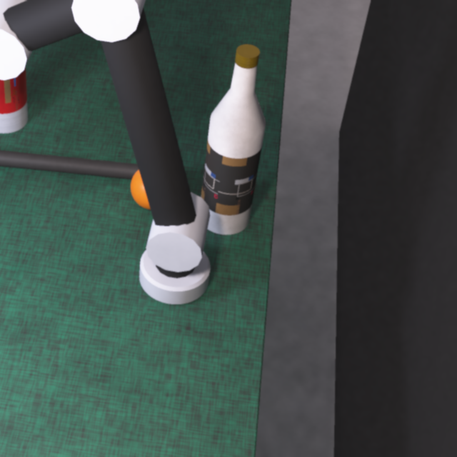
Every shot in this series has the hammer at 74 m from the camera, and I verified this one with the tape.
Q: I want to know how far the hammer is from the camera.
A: 74 m can't be right. It looks like about 1.55 m.
